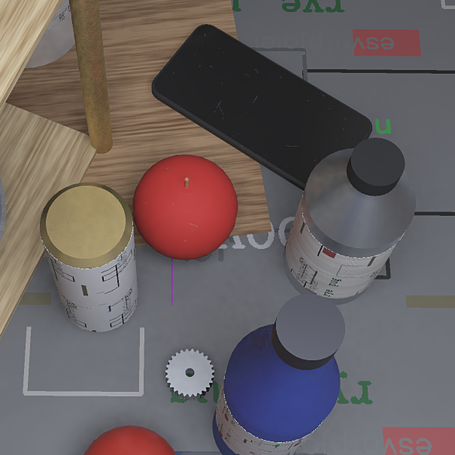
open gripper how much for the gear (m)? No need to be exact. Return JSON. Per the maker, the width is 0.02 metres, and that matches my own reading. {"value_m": 0.02}
